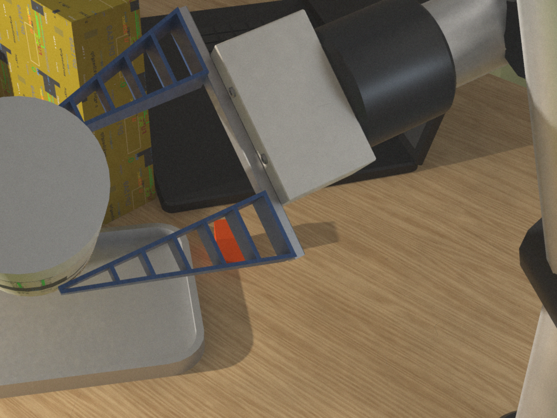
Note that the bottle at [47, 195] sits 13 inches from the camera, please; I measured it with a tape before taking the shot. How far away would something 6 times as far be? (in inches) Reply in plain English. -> That would be 78 inches.
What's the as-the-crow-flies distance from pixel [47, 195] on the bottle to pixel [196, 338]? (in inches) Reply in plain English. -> Measured in 3D, the distance from pixel [47, 195] on the bottle to pixel [196, 338] is 16.3 inches.
